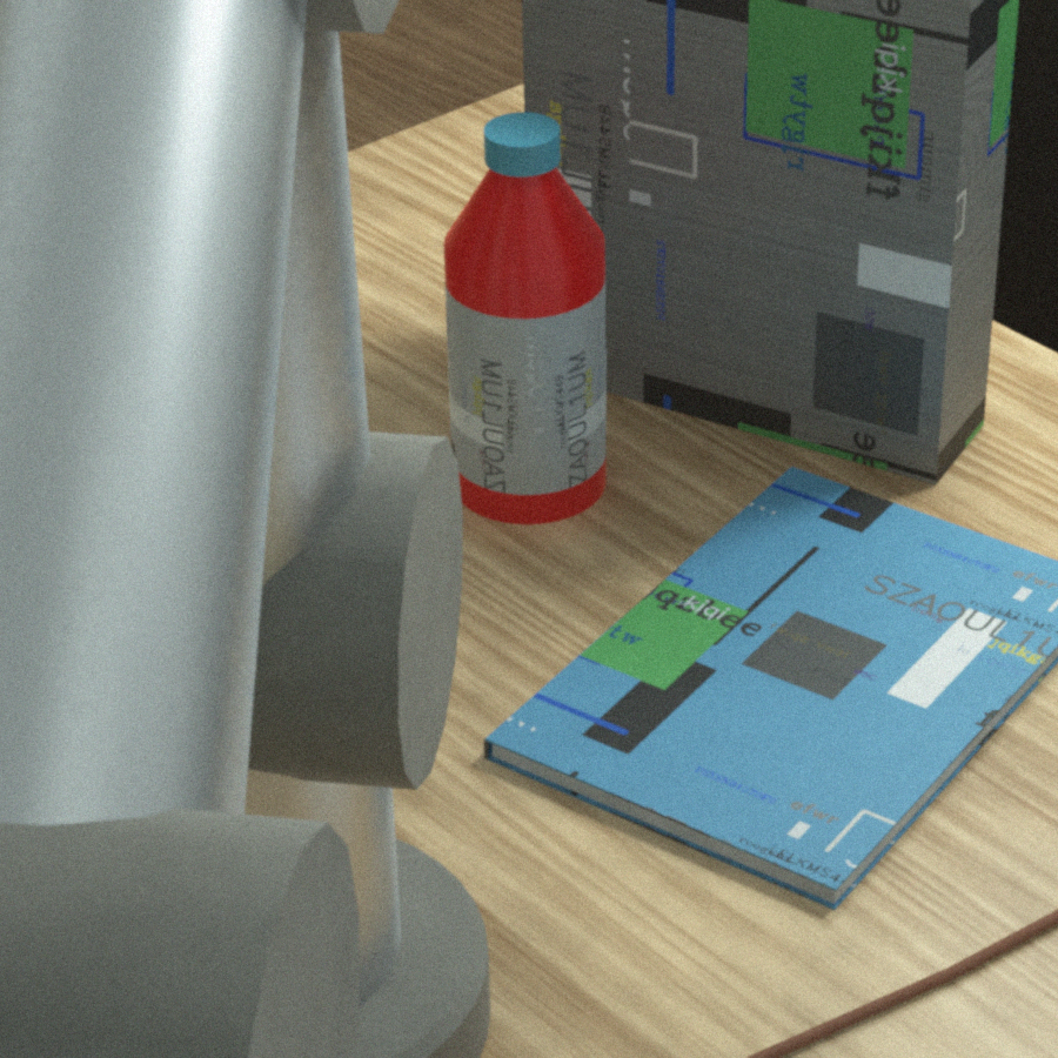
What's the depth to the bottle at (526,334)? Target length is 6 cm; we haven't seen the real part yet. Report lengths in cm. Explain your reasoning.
Physical size ≈ 17.2 cm
Opposite edges: (523, 112), (526, 523)
Size in the image = √((526 − 523)² + (523 − 112)²) = 411 px
Focal length ≈ 2930 px
Distance from the camera = focal length × physical size ÷ size in the image = 2930 × 17.2 ÷ 411 = 122.6 cm
